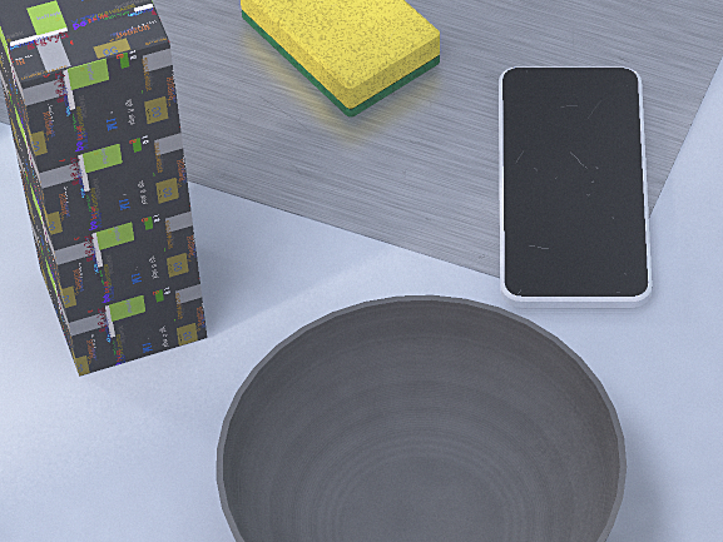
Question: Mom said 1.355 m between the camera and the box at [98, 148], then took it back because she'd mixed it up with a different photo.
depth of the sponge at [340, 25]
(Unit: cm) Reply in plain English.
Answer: The scene depth at the sponge at [340, 25] is 135.9 centimetres.

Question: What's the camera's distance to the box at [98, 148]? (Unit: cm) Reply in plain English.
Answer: Along the camera's viewing axis, the box at [98, 148] is 113.9 centimetres out.

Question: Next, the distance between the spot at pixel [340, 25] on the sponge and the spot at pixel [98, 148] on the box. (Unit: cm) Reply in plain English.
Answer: The 3D distance between the spot at pixel [340, 25] on the sponge and the spot at pixel [98, 148] on the box comes to 25.4 centimetres.

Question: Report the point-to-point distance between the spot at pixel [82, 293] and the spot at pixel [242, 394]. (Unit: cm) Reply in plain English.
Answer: Taking depth into account, the spot at pixel [82, 293] and the spot at pixel [242, 394] are 9.4 centimetres apart.

